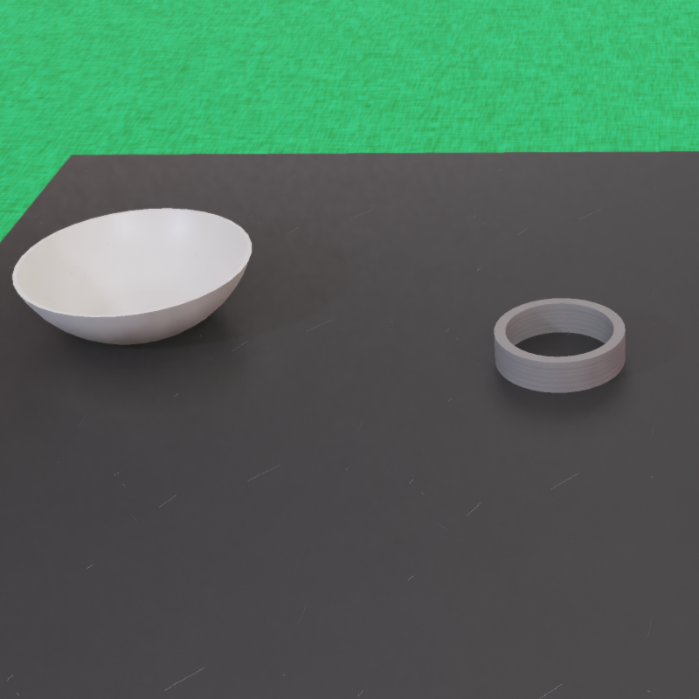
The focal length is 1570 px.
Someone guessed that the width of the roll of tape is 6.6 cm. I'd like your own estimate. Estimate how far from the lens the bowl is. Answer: 124.7 cm.
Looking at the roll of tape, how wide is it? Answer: 8.9 cm.
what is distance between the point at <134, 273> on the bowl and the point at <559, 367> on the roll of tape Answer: 37.8 cm.
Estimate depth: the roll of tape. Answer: 106.2 cm.
